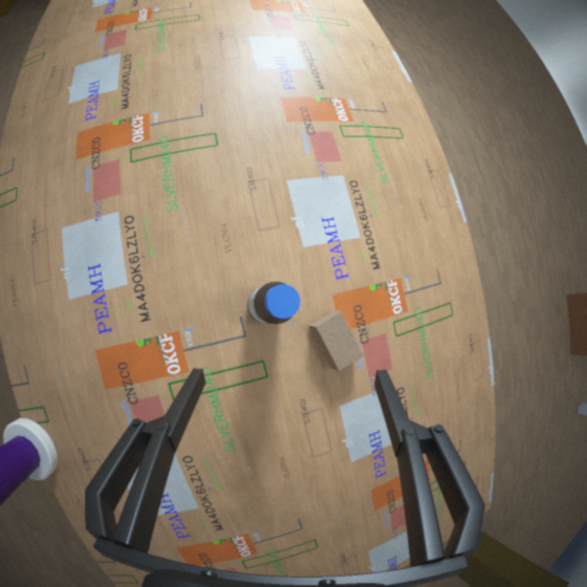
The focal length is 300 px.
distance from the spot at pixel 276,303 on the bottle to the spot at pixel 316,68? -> 17.1 in
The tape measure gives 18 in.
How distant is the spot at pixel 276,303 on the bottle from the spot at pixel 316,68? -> 18 in
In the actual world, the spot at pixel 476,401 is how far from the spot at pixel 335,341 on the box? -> 13.7 in
